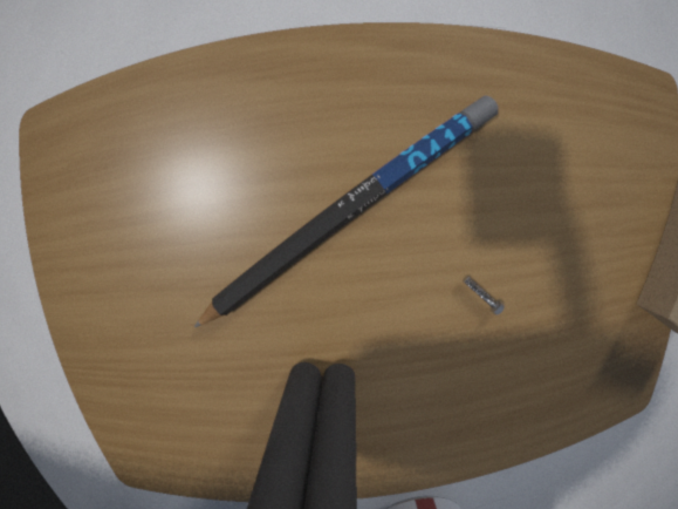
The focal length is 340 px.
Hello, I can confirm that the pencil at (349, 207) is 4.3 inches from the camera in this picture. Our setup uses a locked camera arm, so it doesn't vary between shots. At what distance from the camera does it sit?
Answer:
4.3 inches.
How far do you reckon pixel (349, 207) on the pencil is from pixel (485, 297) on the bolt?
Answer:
Around 2.5 inches.
